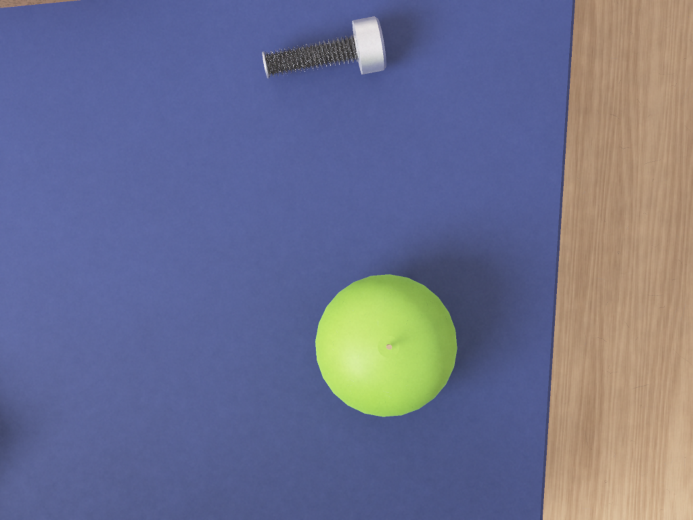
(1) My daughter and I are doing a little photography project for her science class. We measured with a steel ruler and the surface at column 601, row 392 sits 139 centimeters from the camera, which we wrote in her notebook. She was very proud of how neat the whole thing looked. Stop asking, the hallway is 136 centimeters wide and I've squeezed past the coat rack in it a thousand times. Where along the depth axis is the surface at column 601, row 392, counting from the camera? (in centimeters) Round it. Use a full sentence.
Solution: The camera is separated from the surface at column 601, row 392 by 139 centimeters.
